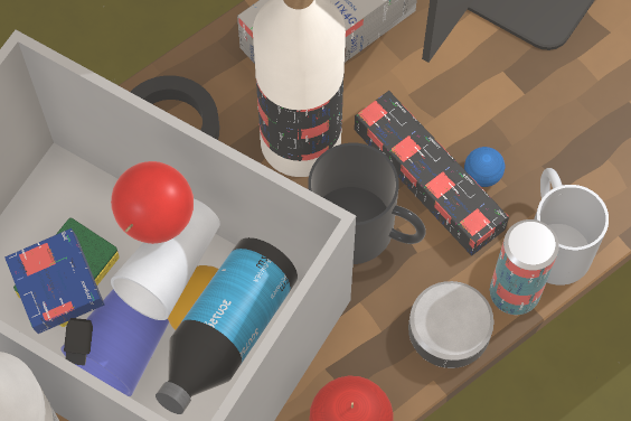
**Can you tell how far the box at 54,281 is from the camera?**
1.5 m

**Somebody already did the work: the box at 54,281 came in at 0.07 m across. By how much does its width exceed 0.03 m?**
0.04 m

